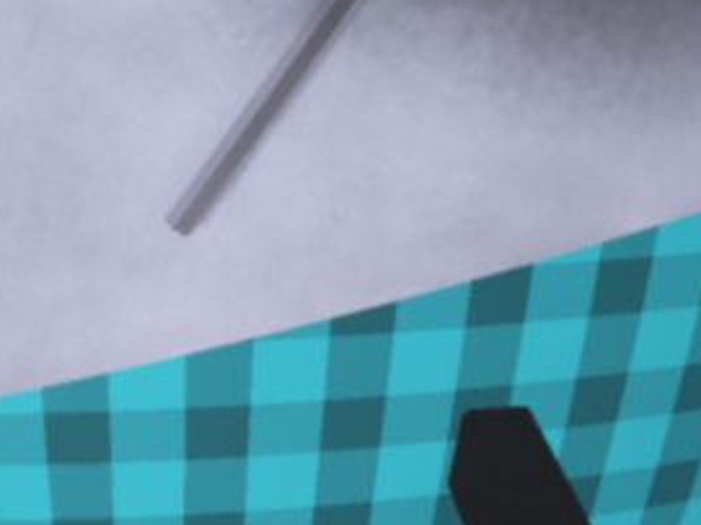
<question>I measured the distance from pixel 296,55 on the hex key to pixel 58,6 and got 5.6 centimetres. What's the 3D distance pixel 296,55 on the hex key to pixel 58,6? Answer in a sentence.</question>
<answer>No need to estimate: it's 5.6 centimetres.</answer>
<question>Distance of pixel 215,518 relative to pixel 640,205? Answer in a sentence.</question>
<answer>I get 15.2 centimetres.</answer>
